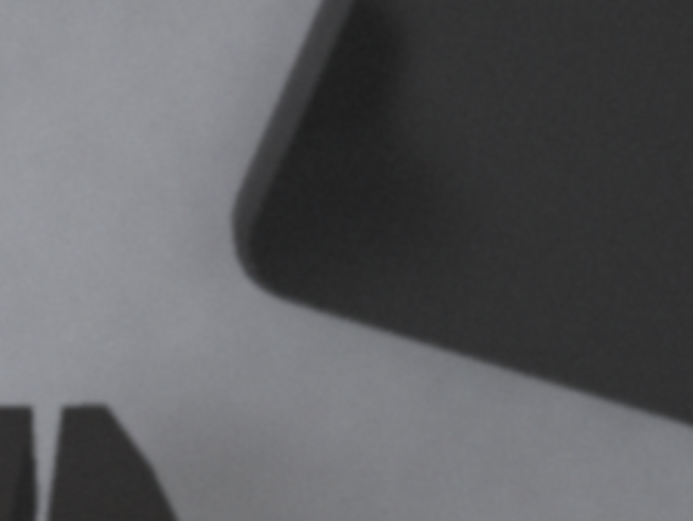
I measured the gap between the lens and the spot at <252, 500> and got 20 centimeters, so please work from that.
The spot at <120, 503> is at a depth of 10.7 centimeters.
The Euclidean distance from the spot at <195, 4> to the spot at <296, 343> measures 6.8 centimeters.
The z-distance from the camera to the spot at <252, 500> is 20 centimeters.
